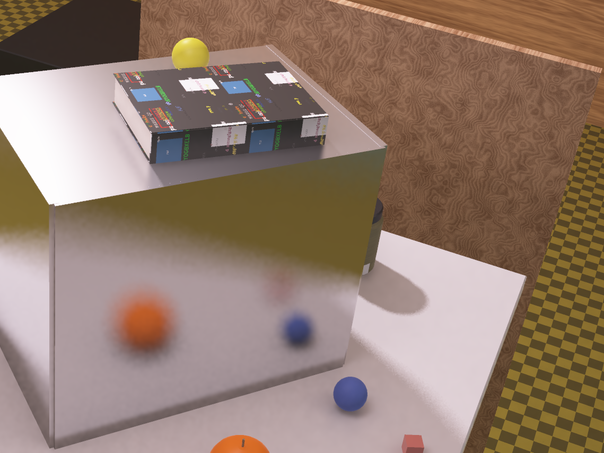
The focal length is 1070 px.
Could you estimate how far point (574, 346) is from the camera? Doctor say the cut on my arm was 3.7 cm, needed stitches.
about 290.8 cm

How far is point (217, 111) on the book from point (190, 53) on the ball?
about 13.8 cm

